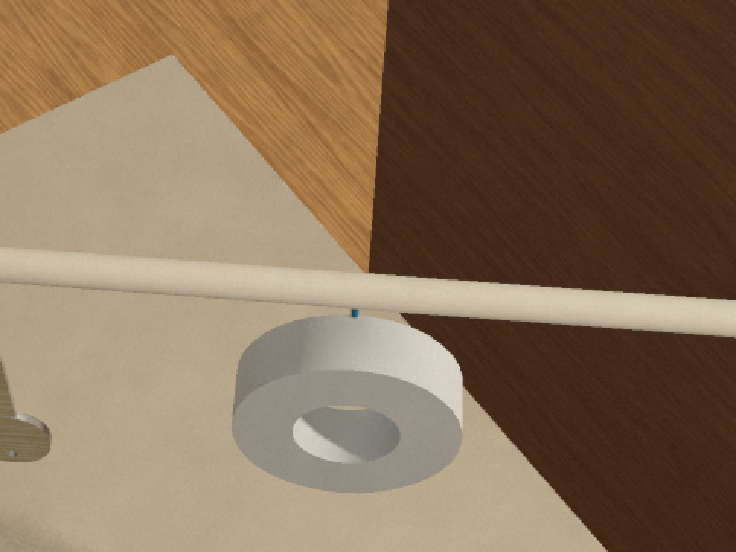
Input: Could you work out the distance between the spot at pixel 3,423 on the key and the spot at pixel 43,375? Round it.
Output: 44 centimeters
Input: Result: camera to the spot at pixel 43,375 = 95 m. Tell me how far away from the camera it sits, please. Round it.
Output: Roughly 95 centimeters. The 95 m figure must have the wrong number or unit.
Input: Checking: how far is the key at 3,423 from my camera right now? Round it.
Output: 52 centimeters
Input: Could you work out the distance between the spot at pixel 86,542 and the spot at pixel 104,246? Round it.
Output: 21 centimeters
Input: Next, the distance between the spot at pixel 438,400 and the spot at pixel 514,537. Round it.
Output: 45 centimeters
